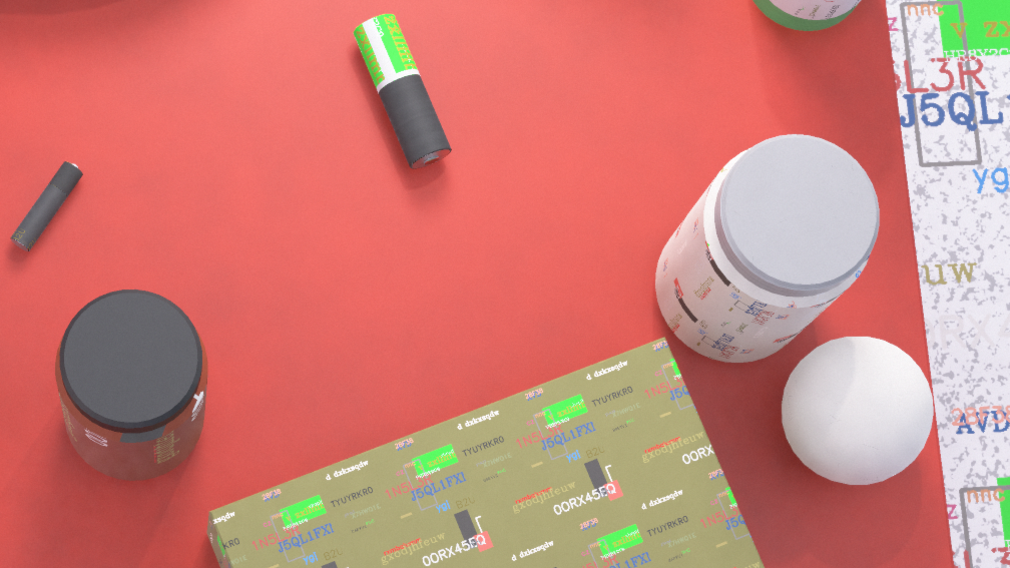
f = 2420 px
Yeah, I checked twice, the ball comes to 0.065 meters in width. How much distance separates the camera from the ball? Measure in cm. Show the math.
Actual span: about 6.5 cm (as stated)
Endpoints: (782, 410), (933, 410)
Span in pixels = 933 - 782 = 151 px
Depth = focal length * actual span / span in pixels = 2420 * 6.5 / 151 = 104.2 cm
